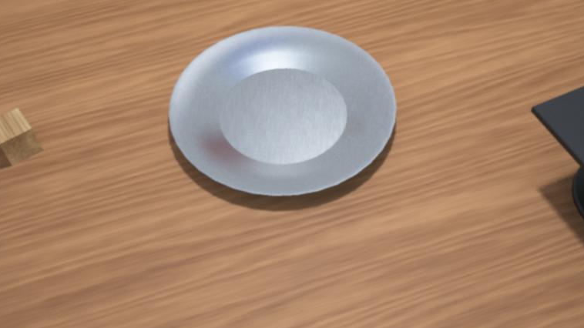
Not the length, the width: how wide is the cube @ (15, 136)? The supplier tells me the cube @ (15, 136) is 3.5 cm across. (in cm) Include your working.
Actual span = 3.5 cm, as given
No estimate is needed, so the answer is 3.5 cm.
